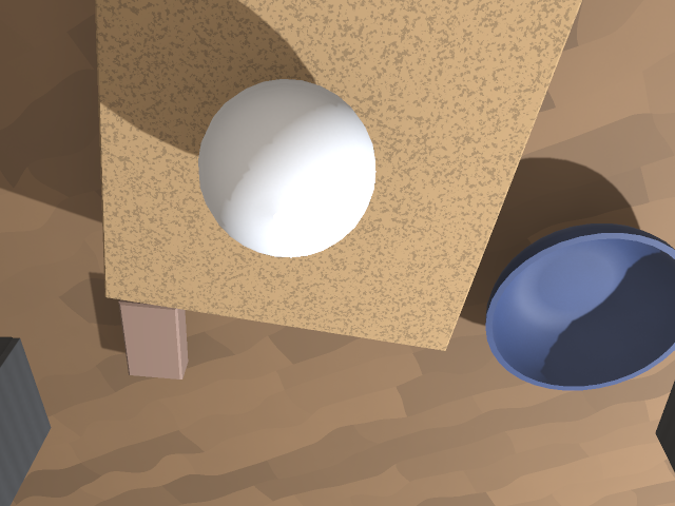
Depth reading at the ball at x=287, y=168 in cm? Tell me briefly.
17.8 cm or so.

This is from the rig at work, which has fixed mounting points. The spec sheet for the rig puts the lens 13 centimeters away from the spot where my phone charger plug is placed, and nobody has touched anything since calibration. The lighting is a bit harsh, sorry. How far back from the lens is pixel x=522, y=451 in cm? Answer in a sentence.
The camera is 40 cm from pixel x=522, y=451.

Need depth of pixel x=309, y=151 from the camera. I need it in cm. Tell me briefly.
Looks like 17.9 cm.

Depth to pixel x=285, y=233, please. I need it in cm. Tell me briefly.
Roughly 18.8 cm from the viewpoint.

